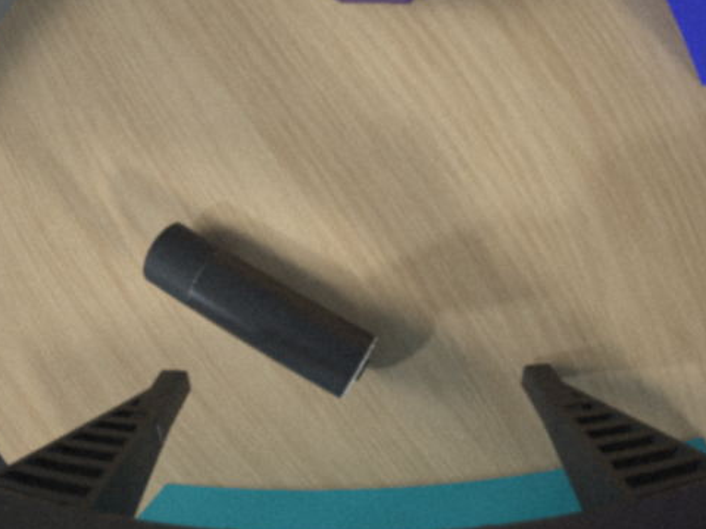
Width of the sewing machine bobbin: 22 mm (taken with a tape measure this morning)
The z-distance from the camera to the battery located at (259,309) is 127 mm.
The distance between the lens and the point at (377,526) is 140 mm.
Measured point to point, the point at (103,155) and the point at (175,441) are 119 mm apart.
